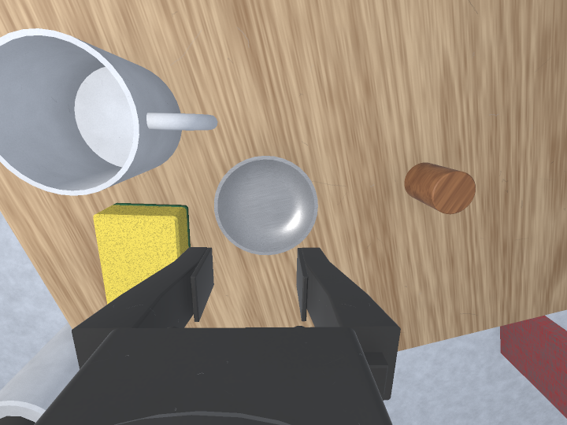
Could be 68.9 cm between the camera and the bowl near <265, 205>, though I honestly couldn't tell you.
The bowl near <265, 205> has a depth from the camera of 26.1 cm.
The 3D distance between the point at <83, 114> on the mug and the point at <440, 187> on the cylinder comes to 28.8 cm.
